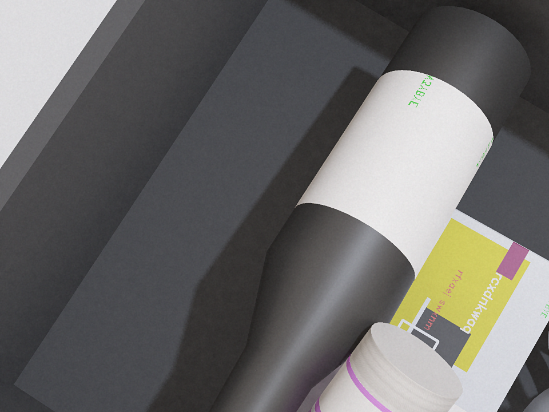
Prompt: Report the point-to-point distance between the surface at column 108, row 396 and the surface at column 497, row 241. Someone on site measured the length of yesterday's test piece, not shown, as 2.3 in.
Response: That's roughly 8.6 in.

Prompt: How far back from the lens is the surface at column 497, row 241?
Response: Approximately 16 in.

